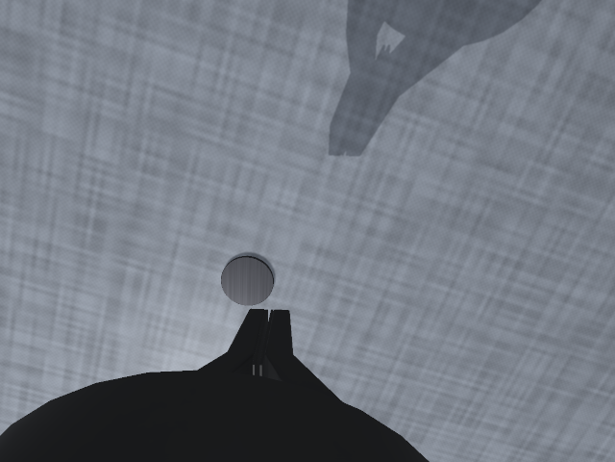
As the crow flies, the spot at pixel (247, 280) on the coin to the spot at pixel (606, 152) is 16.5 centimeters.
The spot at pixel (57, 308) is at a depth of 16.4 centimeters.
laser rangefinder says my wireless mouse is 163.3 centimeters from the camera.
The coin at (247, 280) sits 15.8 centimeters from the camera.
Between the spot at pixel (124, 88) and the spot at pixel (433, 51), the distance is 12.5 centimeters.
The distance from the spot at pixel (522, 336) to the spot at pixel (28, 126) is 24.3 centimeters.
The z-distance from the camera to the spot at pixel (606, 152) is 14.5 centimeters.
